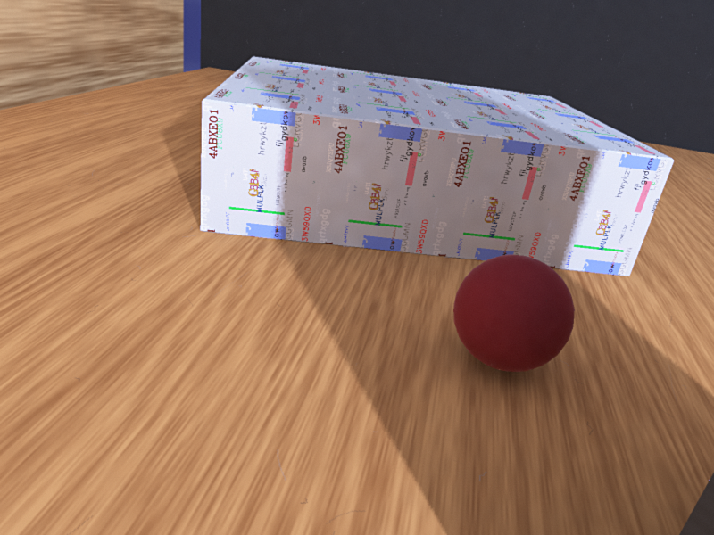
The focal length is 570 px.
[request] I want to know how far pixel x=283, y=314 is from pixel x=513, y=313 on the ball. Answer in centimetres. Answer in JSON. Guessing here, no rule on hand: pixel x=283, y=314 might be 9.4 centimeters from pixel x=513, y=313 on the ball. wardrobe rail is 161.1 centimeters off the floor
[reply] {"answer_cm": 8.4}
